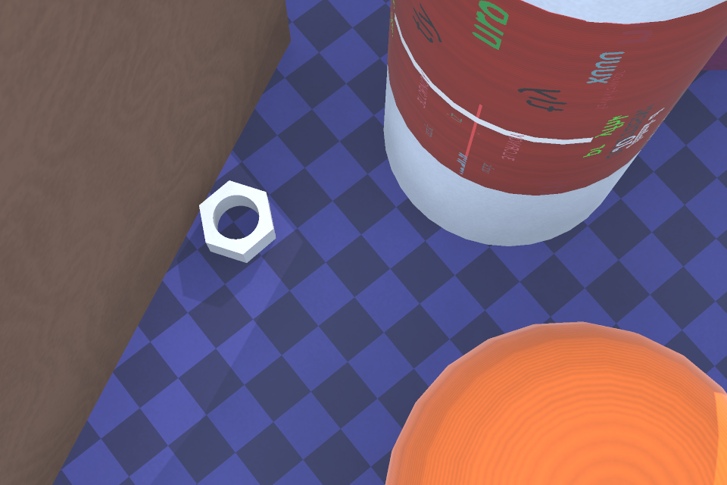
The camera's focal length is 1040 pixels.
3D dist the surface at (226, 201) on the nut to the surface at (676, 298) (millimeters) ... 110
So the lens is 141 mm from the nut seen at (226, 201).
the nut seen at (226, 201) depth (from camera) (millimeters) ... 141
